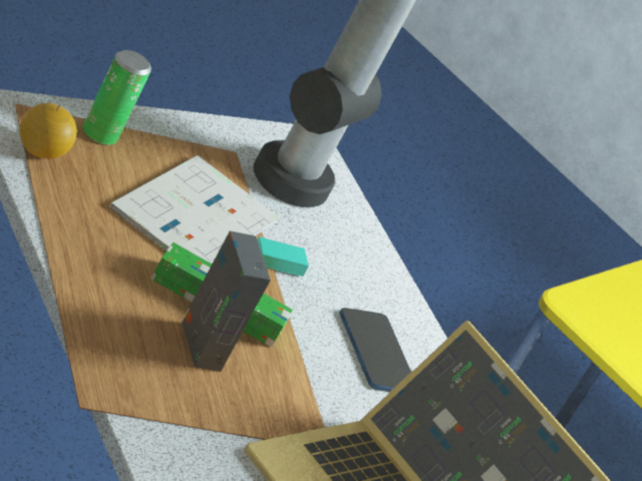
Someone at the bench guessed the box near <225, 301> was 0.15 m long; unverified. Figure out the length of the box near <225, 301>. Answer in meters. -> 0.18 m.
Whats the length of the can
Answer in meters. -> 0.14 m.
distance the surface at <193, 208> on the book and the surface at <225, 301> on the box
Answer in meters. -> 0.34 m.
